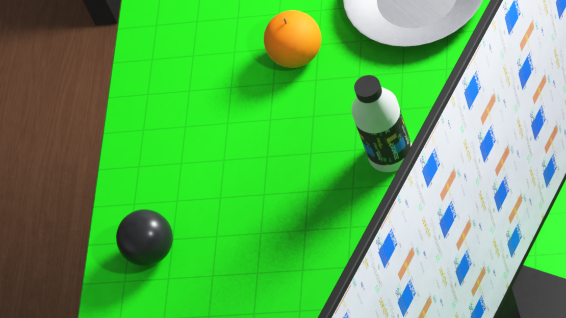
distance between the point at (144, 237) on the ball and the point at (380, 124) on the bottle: 0.3 metres
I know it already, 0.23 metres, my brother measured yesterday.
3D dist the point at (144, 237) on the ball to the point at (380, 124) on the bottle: 0.23 metres
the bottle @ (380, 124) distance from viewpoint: 1.81 metres
